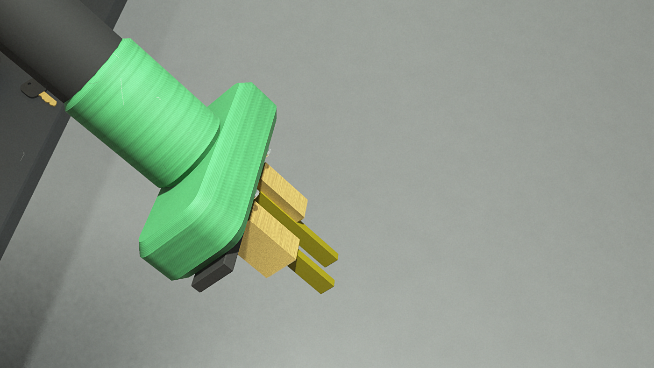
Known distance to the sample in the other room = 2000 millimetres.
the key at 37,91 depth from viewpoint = 871 millimetres
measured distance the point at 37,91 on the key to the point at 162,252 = 597 millimetres
